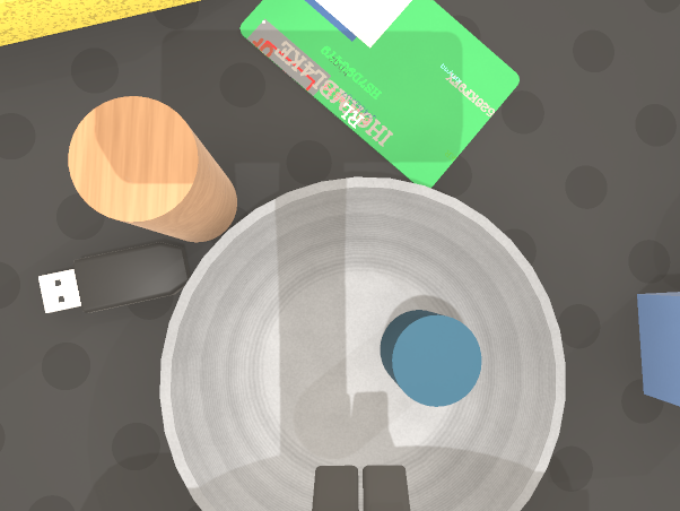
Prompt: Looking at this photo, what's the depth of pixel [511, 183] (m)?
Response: 0.202 meters.

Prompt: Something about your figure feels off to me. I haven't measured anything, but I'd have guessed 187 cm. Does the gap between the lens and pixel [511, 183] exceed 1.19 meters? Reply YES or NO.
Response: NO.

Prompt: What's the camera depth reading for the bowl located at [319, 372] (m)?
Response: 0.191 meters.

